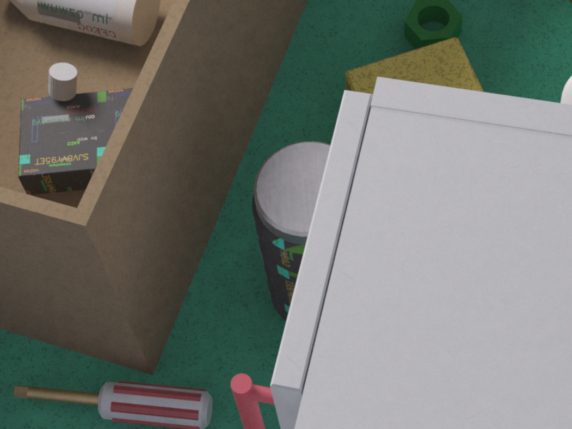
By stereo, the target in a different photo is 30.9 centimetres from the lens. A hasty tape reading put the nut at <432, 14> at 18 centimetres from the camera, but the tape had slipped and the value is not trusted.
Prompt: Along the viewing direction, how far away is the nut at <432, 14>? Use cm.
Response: Its depth is about 102.6 centimetres.

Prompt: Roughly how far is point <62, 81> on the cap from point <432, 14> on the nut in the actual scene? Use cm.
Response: I get 29 centimetres.

